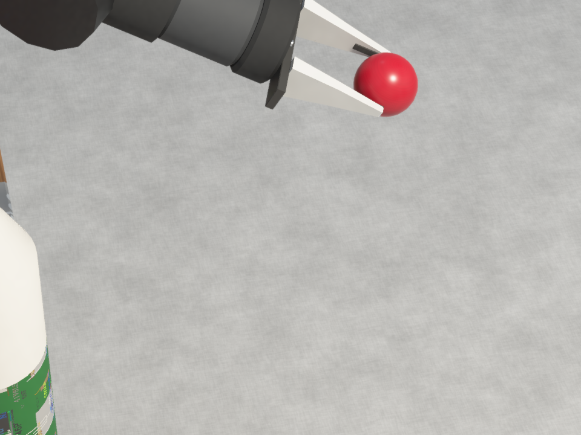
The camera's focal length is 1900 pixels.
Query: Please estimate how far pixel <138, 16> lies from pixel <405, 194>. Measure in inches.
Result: 58.2 inches
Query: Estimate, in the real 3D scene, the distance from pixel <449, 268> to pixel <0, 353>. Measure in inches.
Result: 54.9 inches
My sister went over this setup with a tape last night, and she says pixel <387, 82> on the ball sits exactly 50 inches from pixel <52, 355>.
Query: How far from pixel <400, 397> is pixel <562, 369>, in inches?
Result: 8.4 inches
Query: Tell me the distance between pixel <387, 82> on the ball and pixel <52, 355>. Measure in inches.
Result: 50 inches
